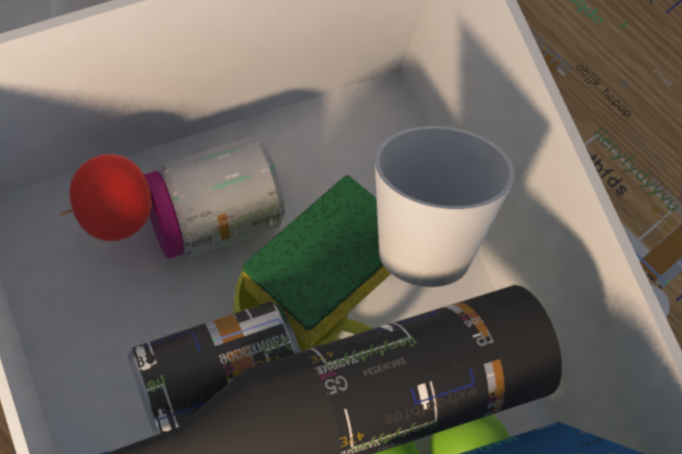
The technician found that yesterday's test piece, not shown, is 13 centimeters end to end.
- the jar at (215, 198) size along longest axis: 10.4 centimeters
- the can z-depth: 69.9 centimeters
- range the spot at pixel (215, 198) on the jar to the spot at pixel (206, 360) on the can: 17.7 centimeters
